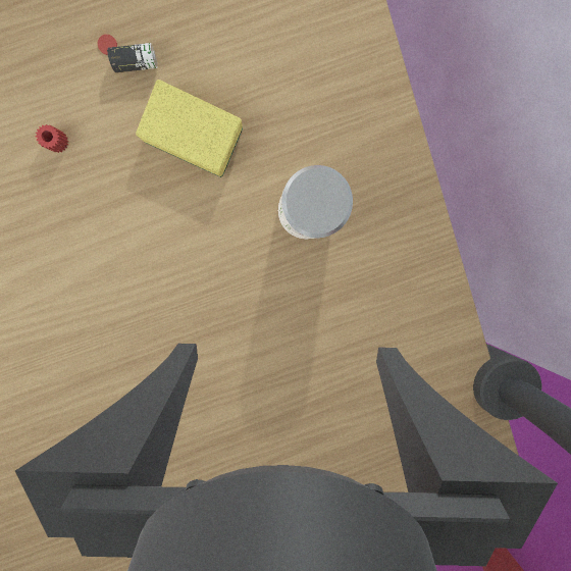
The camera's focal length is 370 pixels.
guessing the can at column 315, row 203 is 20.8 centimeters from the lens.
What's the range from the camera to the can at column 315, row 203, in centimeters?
I'd say 37.5 centimeters.

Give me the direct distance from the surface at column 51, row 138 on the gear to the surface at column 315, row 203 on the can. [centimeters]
Somewhere around 34.4 centimeters.

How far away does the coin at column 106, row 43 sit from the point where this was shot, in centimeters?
Depth: 44.5 centimeters.

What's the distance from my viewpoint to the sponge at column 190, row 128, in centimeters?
It's 43.3 centimeters away.

